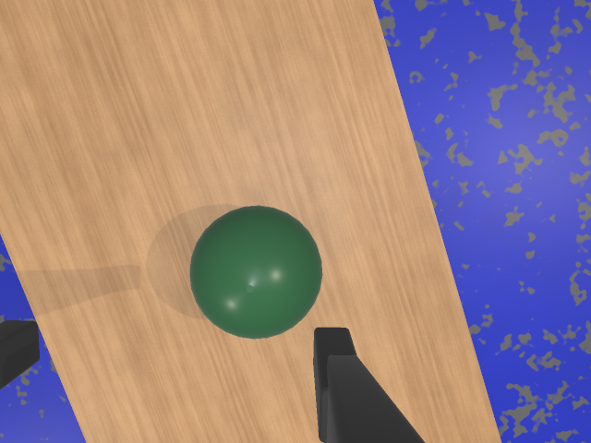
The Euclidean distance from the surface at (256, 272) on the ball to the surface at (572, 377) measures 21.4 cm.
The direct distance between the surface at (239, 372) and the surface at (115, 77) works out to 18.5 cm.
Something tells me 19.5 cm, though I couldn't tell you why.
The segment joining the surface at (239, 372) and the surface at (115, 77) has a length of 18.5 cm.
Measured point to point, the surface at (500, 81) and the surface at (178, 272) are 21.4 cm apart.
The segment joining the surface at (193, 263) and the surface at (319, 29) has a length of 14.4 cm.
